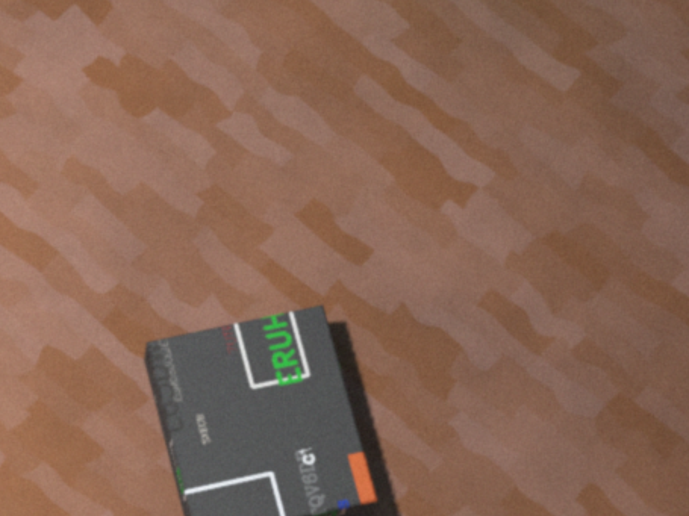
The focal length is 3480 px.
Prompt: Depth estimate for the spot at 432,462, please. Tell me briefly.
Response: Estimated at 1.5 m.

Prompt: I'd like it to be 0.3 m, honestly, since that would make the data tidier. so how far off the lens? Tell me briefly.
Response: About 1.5 m.

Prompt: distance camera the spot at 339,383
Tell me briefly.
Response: 1.4 m.

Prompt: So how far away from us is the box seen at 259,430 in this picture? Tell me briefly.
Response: Maybe 1.4 m.

